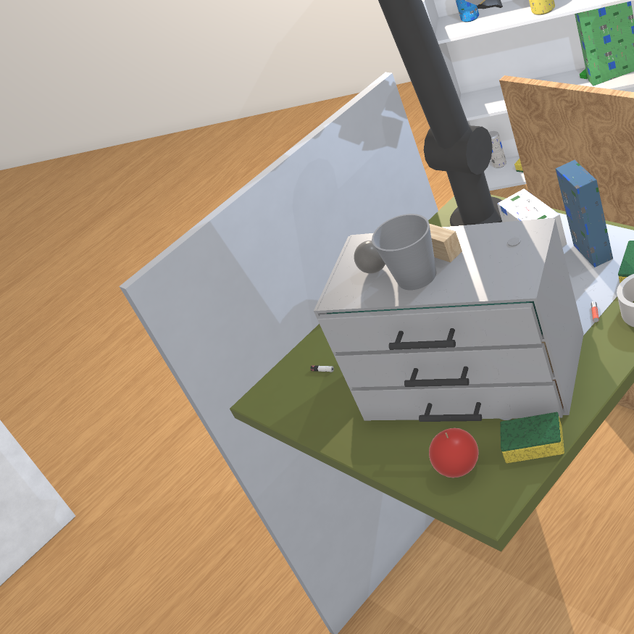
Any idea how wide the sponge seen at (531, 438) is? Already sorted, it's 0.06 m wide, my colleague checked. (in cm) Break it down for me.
True span ≈ 6.0 cm, as given
Answer: 6.0 cm
